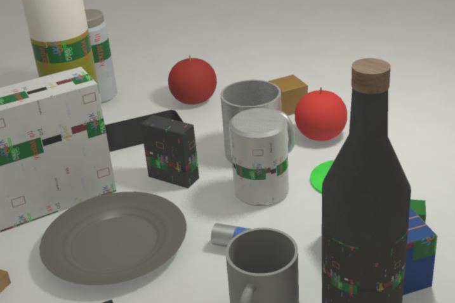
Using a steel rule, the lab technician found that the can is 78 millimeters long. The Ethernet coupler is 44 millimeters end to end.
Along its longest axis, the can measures 78 millimeters.
